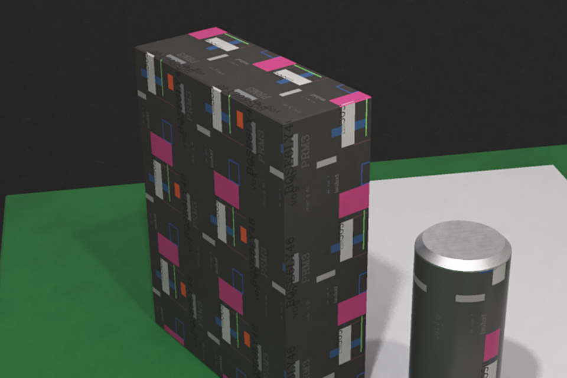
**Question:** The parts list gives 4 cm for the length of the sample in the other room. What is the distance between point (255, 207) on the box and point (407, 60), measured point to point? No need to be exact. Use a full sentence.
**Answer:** Going straight from point (255, 207) on the box to point (407, 60) covers 277 cm.

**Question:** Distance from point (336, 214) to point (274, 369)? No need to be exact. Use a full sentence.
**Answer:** The vector from point (274, 369) to point (336, 214) has a length of 10 cm.

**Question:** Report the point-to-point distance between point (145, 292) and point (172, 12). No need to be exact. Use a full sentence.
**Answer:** In the real scene, point (145, 292) and point (172, 12) are separated by 305 cm, point to point.

